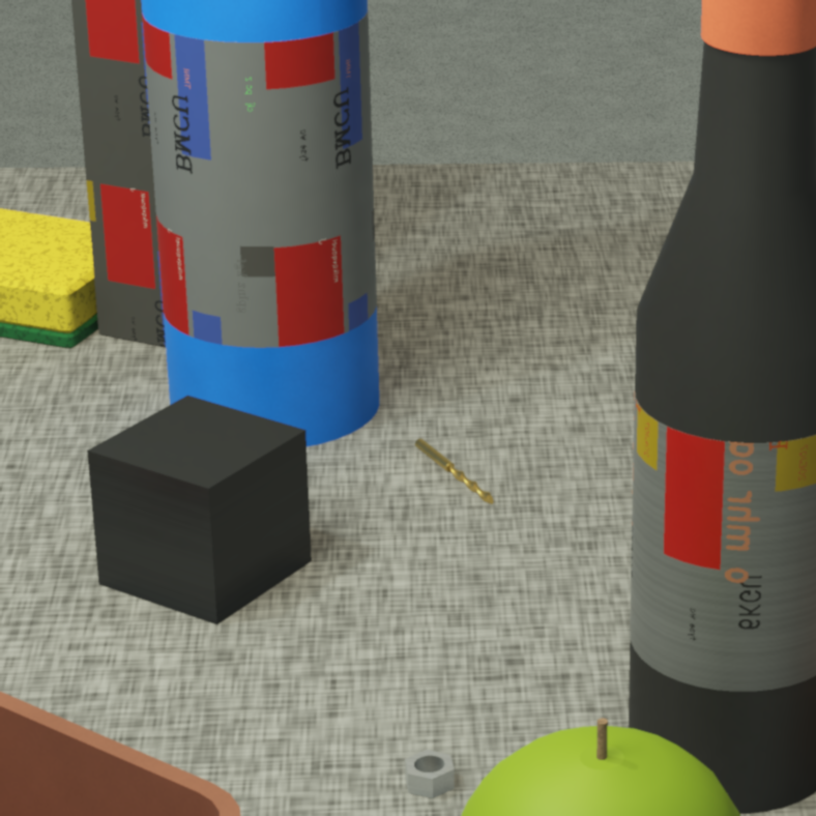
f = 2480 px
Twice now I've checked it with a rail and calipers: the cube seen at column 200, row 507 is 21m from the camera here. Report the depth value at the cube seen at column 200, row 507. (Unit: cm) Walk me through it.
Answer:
21m can't be right, so I'll go by the picture.
Real span ≈ 6.7 cm
Edges: (93, 515), (309, 505)
Apparent span = sqrt((309 - 93)^2 + (515 - 505)^2) = 216 px
Distance = focal length * real span / apparent span = 2480 * 6.7 / 216 = 76.9 cm
